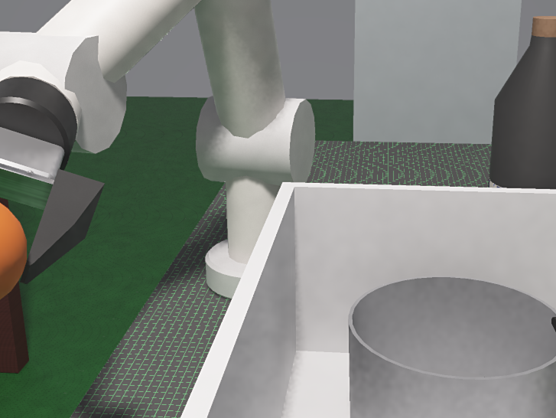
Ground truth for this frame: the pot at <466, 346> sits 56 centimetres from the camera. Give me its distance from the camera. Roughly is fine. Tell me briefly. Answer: Depth: 56 centimetres.
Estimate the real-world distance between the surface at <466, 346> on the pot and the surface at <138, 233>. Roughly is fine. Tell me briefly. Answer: Straight line: 181 centimetres.
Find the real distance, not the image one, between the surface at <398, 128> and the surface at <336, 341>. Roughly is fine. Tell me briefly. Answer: I get 156 centimetres.
